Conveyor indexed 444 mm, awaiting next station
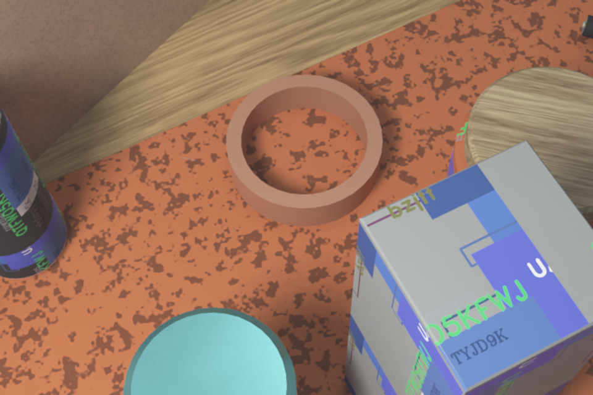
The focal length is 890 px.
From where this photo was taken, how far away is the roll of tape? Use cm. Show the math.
Physical span ≈ 9.2 cm
Edge pixels: (227, 150), (381, 150)
Span in the image = 381 − 227 = 154 px
Depth = focal length × physical span ÷ span in the image = 890 × 9.2 ÷ 154 = 53.2 cm
